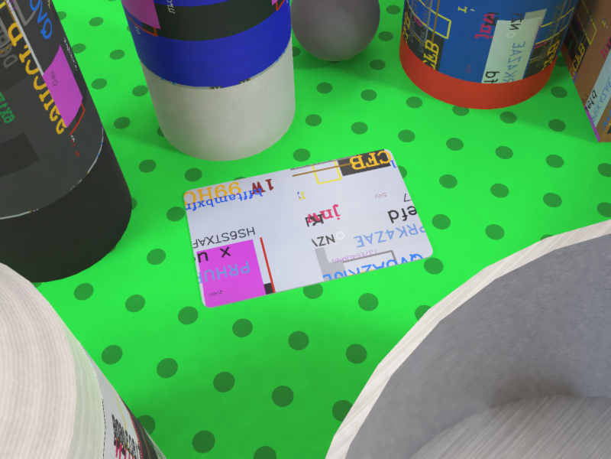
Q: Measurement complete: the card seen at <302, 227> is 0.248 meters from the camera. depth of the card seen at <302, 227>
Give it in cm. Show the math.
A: Depth ≈ 24.8 cm (from the question)
There's nothing to calculate: the depth is 24.8 cm.
